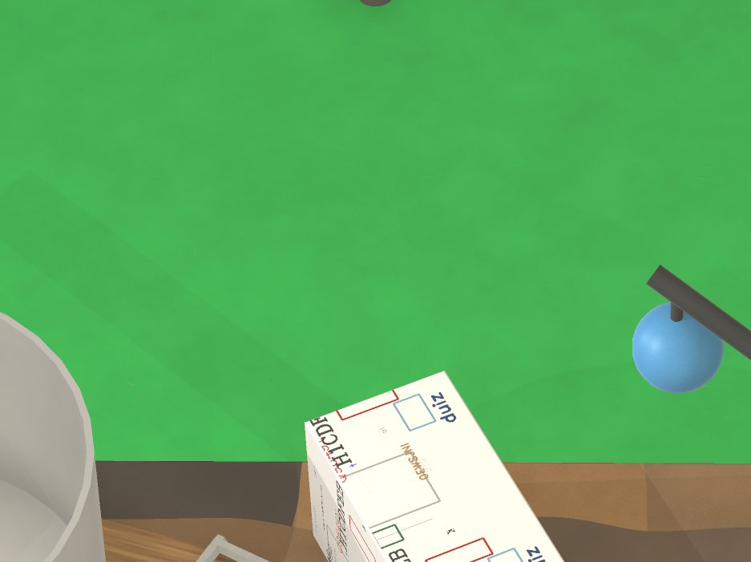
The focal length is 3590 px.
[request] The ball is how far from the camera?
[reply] 40.2 inches
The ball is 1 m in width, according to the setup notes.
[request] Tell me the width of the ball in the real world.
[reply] About 1 inch, going by the photo. Is 1 m a typo?
